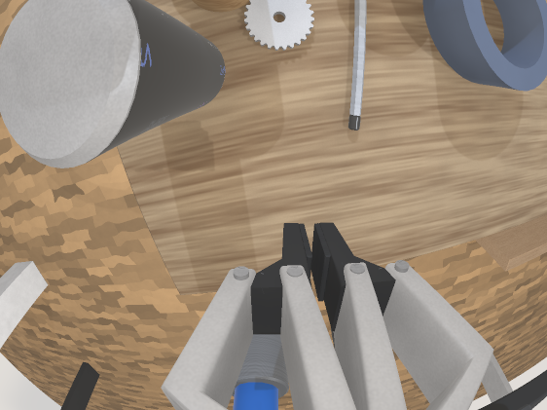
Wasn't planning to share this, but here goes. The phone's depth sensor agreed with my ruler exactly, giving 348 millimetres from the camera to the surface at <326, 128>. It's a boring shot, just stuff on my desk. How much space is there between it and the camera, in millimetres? 348 millimetres.
